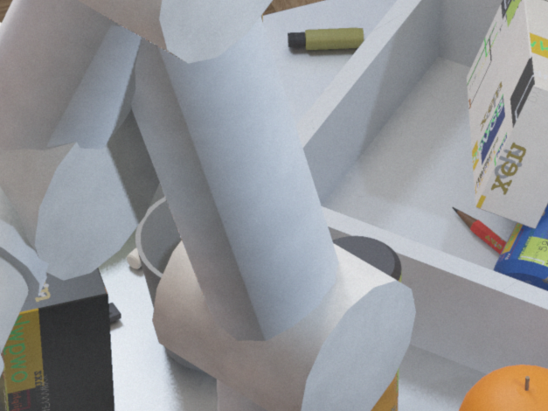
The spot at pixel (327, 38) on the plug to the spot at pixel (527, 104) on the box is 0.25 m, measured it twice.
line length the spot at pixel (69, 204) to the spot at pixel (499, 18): 0.48 m
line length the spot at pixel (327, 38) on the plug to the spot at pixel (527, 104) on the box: 0.25 m
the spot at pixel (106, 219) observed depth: 1.44 m
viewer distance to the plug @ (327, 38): 1.93 m
